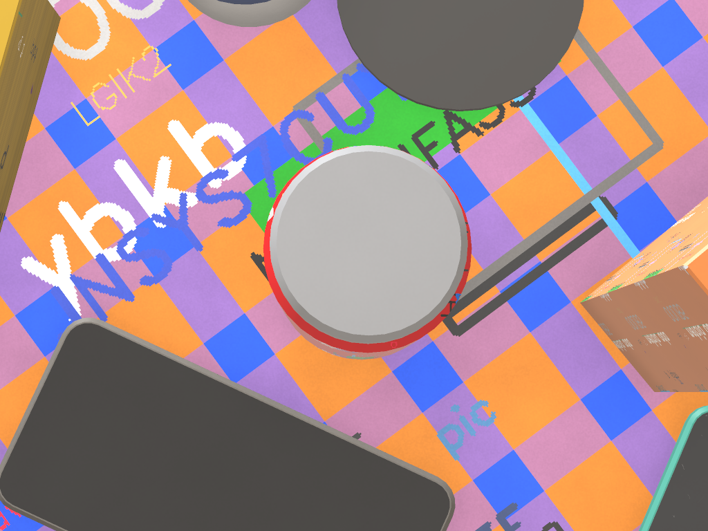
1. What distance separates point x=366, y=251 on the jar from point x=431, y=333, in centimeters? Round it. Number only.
14
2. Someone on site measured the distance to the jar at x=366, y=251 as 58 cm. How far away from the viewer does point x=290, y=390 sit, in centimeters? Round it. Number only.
73
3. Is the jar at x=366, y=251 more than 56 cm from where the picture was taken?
yep
